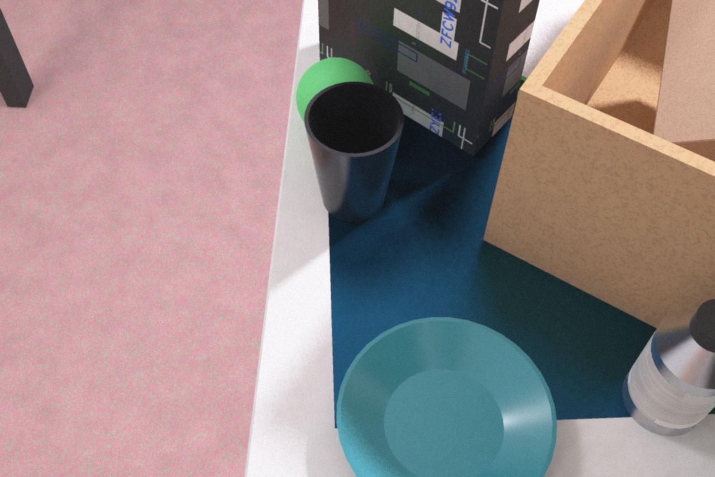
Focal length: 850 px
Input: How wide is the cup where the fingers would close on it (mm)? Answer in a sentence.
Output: I'd estimate 66 millimeters.
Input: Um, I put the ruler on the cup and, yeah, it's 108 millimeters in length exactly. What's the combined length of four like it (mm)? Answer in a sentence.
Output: That would be 432 millimeters.
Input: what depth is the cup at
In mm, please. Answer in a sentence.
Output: It's 672 millimeters away.
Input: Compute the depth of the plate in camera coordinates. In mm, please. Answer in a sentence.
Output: It's 592 millimeters away.
